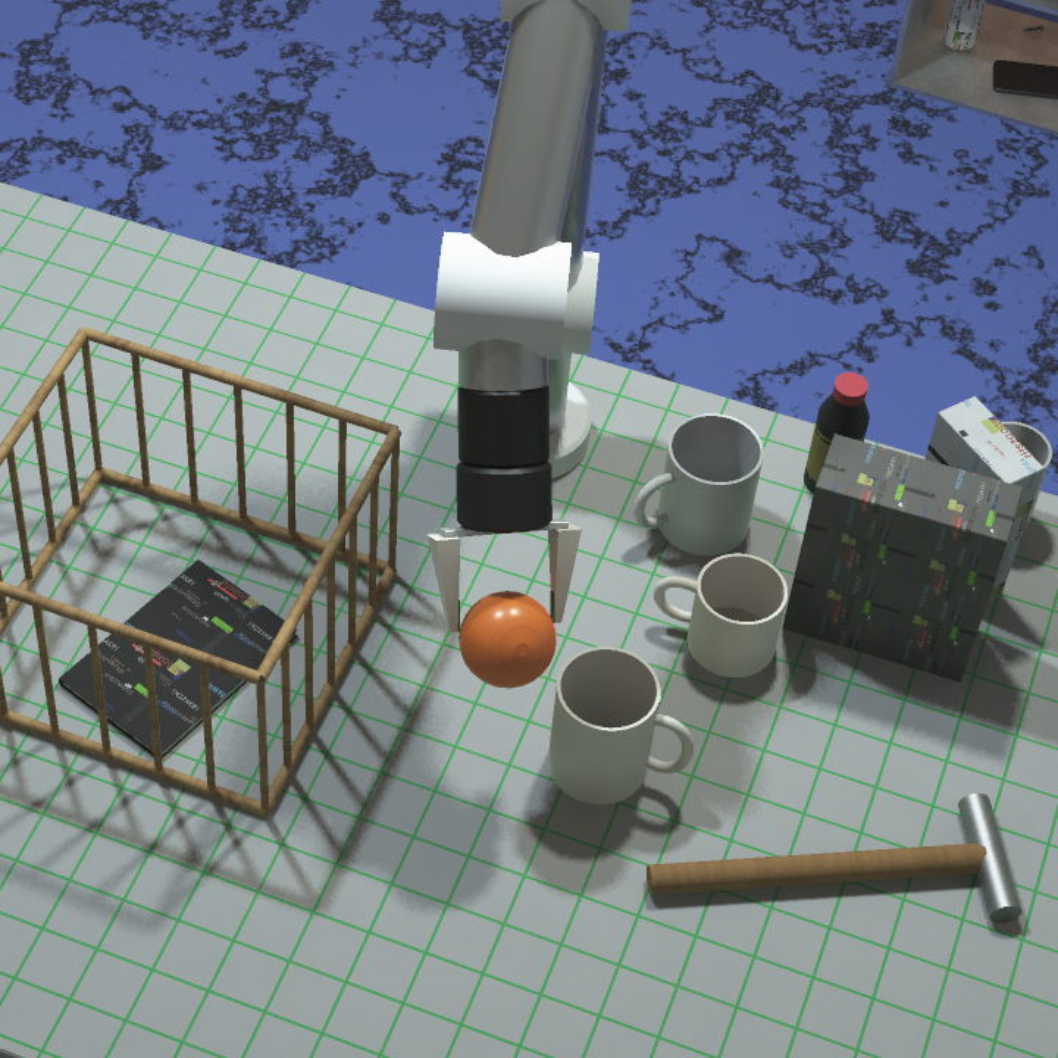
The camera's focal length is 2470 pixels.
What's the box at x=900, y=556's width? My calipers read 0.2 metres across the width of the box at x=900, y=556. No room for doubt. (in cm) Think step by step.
True size = 20.0 cm (from the question)
No estimate is needed, so the answer is 20.0 cm.
